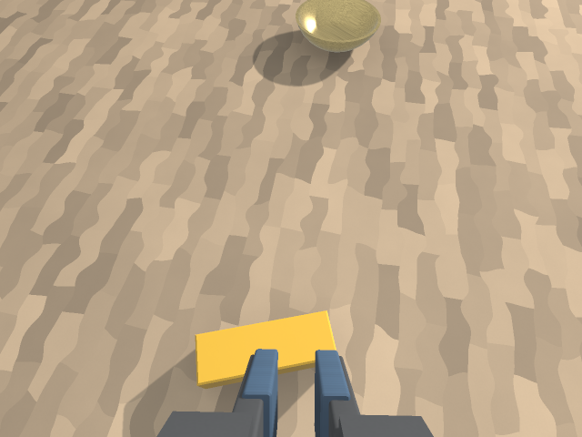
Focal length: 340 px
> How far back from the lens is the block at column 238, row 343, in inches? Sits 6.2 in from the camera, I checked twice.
6.2 in
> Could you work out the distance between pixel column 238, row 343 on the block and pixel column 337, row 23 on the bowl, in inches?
11.5 in
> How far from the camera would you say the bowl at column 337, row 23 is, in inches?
12.4 in
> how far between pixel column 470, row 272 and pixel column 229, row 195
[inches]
6 in
